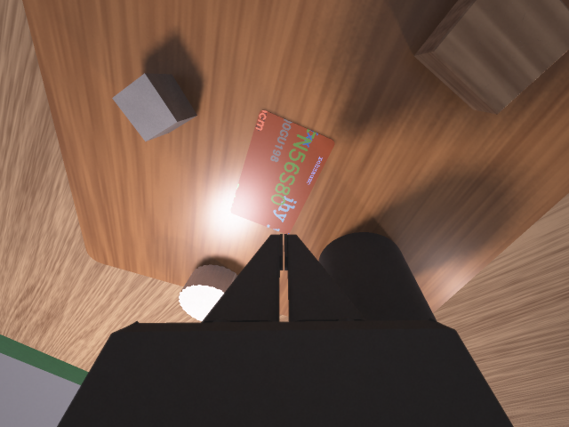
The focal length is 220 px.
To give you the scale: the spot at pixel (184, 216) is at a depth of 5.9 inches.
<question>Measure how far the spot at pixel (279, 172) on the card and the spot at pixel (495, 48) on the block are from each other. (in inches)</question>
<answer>around 3.8 inches</answer>
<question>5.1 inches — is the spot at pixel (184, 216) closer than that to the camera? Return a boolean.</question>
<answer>false</answer>
